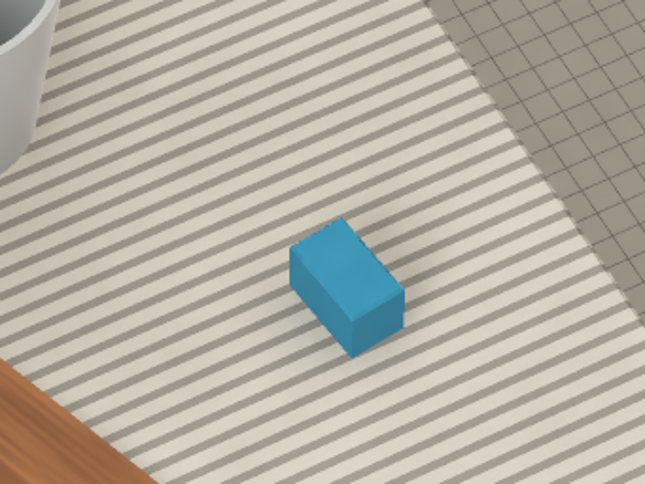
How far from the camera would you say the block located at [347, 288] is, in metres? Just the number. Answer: 1.53
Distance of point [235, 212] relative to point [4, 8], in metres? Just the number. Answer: 0.11
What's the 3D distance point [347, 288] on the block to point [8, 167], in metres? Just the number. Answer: 0.13
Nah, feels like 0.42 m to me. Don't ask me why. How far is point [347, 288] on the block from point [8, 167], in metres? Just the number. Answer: 0.13
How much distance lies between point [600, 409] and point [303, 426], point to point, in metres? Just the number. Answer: 0.1
